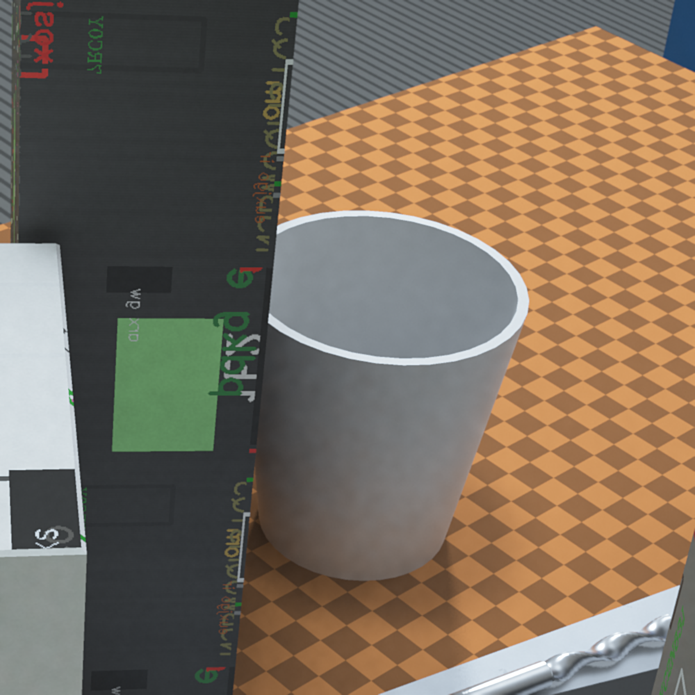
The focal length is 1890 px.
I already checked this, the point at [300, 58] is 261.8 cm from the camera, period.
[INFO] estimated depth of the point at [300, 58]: 261.8 cm
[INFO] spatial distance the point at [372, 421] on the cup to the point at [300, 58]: 222.4 cm
